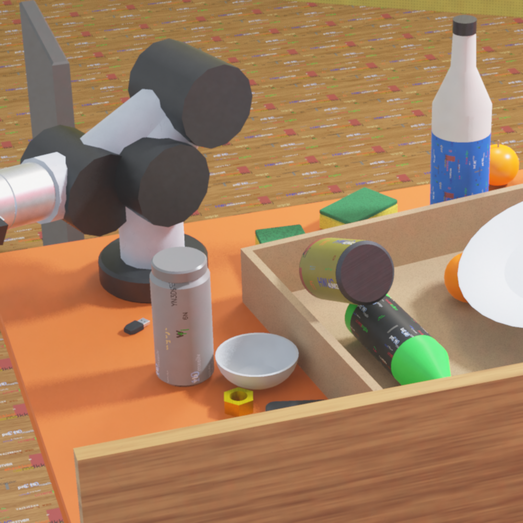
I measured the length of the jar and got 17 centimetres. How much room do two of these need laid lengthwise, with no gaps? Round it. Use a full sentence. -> Going by the figure you gave, it's 34 centimetres.
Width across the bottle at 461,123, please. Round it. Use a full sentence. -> The physical width of the bottle at 461,123 comes out to 8 centimetres.
